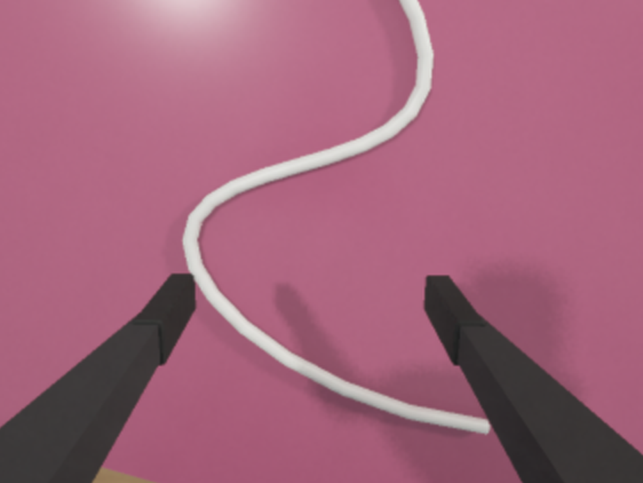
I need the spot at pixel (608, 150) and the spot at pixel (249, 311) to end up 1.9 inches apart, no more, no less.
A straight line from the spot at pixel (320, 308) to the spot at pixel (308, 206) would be 2 inches long.
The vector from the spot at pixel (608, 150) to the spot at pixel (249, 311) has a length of 7.3 inches.
